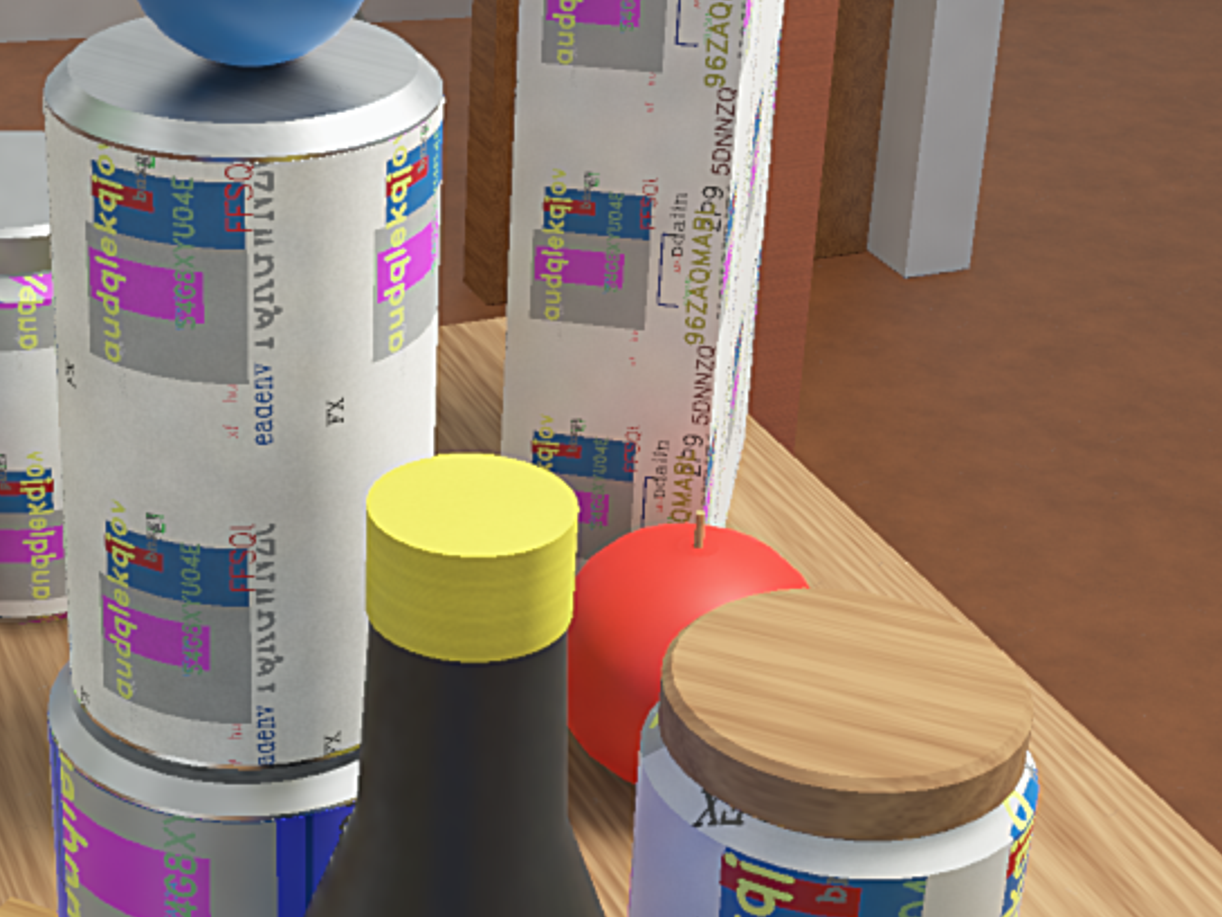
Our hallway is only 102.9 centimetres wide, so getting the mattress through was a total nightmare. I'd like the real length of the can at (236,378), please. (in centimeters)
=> 12.3
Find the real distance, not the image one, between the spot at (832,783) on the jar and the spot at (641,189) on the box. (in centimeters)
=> 23.2
